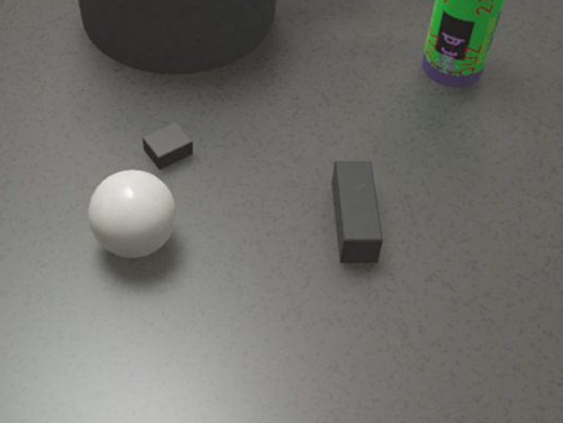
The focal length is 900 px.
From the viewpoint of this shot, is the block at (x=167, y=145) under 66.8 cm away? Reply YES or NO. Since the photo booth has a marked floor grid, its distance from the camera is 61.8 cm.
YES.
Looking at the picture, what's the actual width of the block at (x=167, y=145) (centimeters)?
3.1
